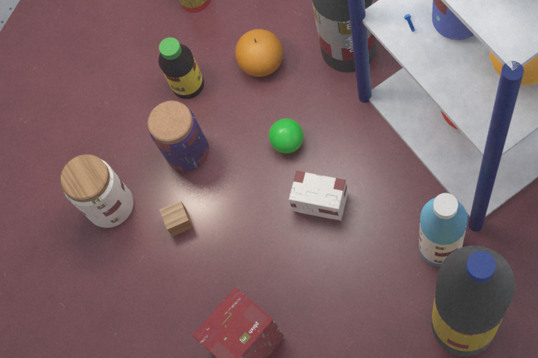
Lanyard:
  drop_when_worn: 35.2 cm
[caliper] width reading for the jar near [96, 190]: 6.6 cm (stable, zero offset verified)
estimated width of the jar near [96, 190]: 6.6 cm
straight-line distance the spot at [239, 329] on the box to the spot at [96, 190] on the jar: 26.3 cm
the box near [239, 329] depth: 107.7 cm
